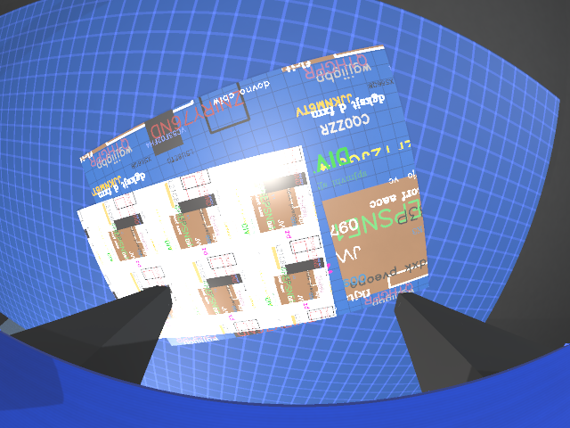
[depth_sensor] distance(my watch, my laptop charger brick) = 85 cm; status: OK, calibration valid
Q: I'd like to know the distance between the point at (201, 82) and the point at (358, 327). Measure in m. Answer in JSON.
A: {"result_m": 0.344}
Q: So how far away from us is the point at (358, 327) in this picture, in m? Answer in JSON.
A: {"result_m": 0.333}
